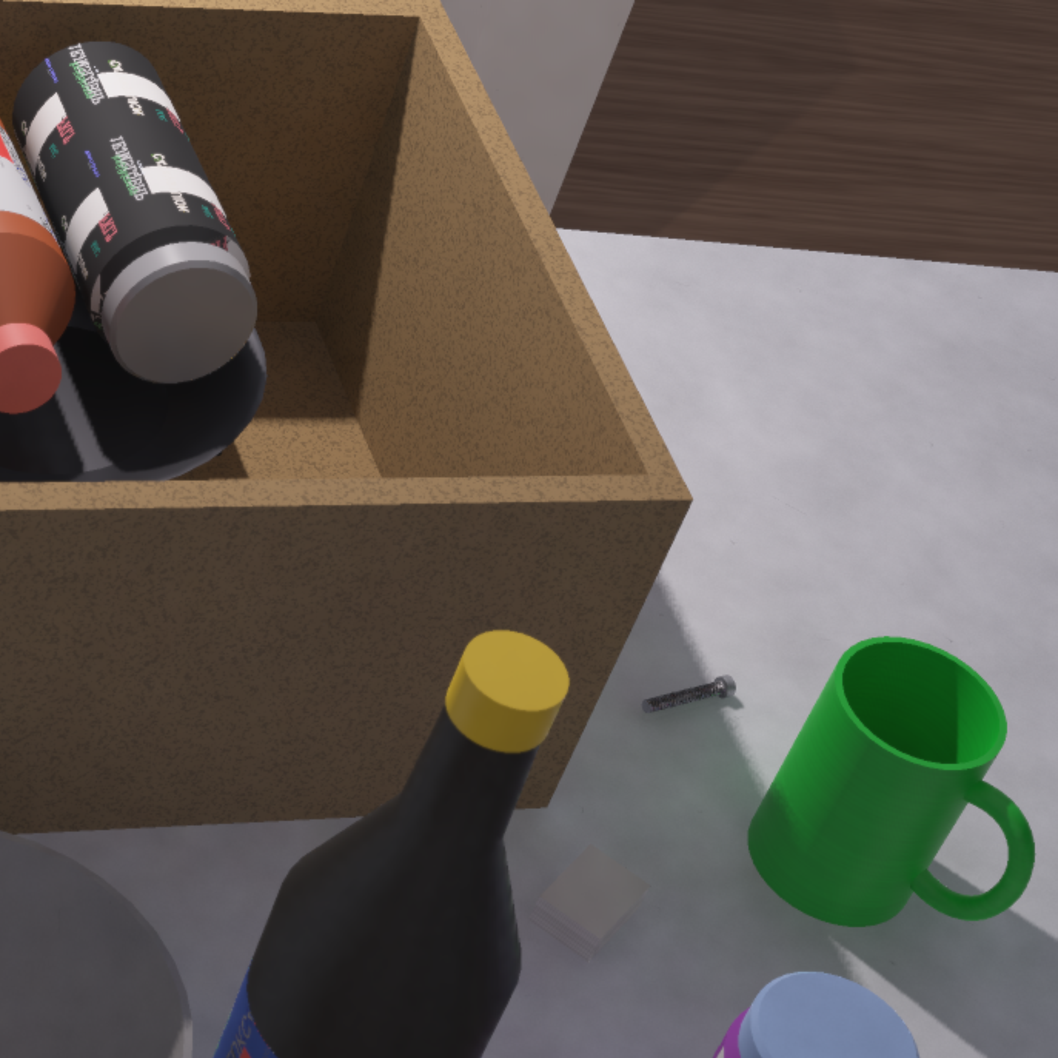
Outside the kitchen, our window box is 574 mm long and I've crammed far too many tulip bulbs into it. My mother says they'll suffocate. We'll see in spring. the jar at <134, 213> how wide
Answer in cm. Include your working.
Distance ≈ 120.5 cm
Edges: (62, 246), (206, 177)
Size in pixels = sqrt((206 - 62)^2 + (246 - 177)^2) = 160 px
Focal length ≈ 3220 px
Actual size = distance * size in pixels / focal length = 120.5 * 160 / 3220 = 6.0 cm
